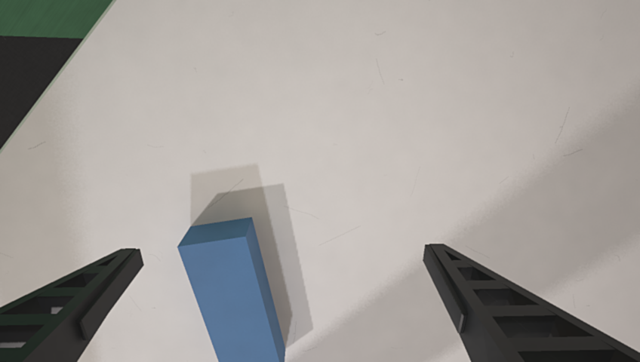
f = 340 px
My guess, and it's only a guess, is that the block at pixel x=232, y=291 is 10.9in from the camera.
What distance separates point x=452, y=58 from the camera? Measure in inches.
about 6.8in
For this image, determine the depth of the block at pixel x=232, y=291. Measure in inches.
about 7.6in
